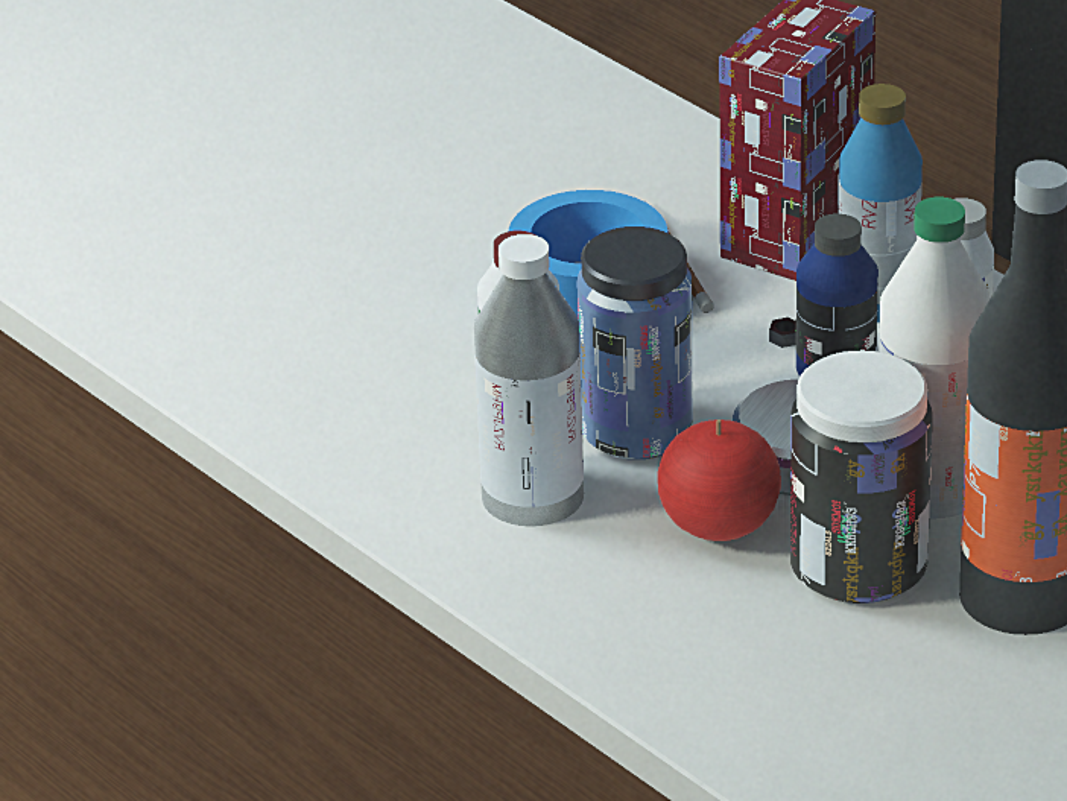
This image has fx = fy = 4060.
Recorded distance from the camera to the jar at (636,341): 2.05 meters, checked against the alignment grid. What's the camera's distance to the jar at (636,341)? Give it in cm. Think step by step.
Distance from the camera = 205.0 cm (given)
There's nothing to calculate: the depth is 205.0 cm.
